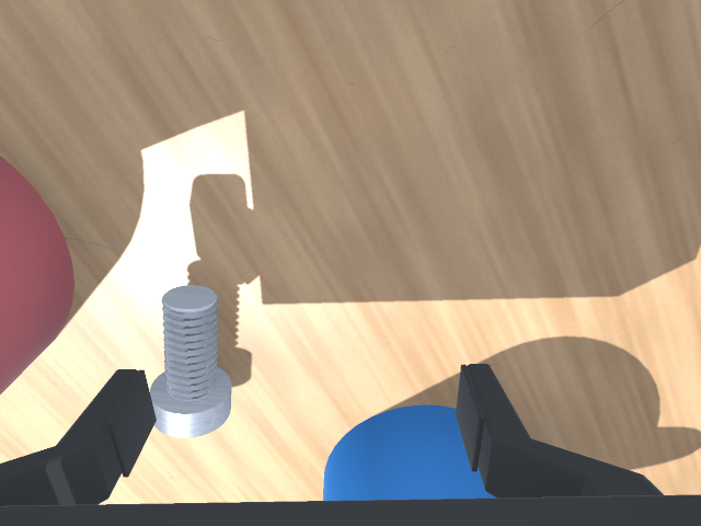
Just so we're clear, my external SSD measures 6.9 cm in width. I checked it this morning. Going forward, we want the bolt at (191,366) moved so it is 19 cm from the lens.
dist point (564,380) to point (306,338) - 9.3 cm
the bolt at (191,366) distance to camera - 14.2 cm
